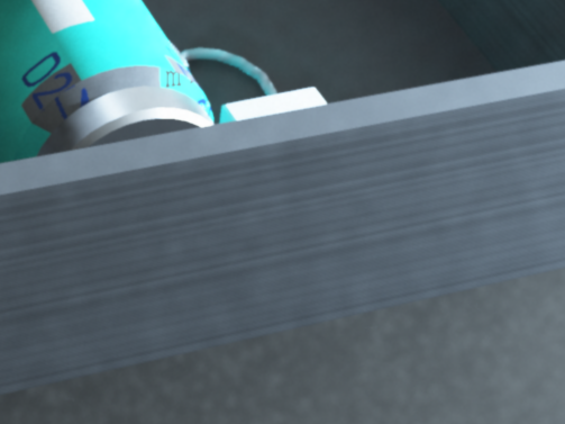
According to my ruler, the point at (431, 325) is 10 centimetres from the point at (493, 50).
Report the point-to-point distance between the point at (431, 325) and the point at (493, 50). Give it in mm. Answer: It comes to 100 mm.
